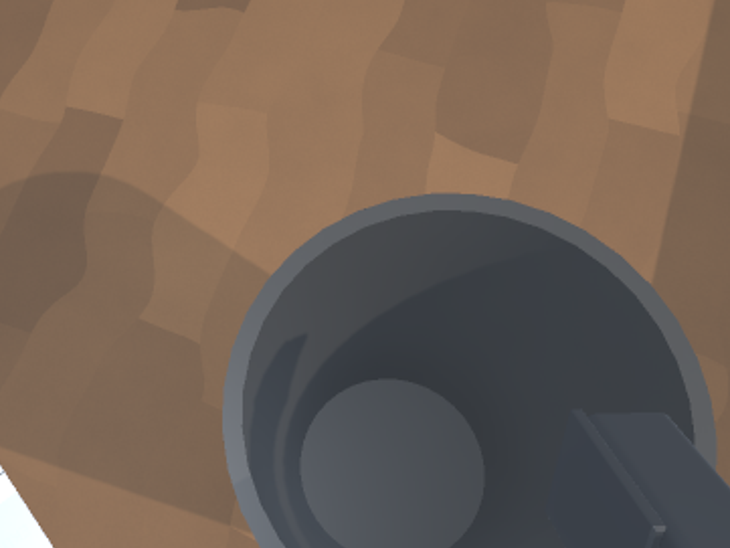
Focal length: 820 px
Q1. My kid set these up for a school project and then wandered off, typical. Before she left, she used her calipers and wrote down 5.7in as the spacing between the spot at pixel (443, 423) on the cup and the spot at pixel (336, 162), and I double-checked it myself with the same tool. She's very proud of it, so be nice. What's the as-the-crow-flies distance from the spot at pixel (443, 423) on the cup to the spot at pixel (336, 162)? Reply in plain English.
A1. The distance from the spot at pixel (443, 423) on the cup to the spot at pixel (336, 162) is 5.7in.

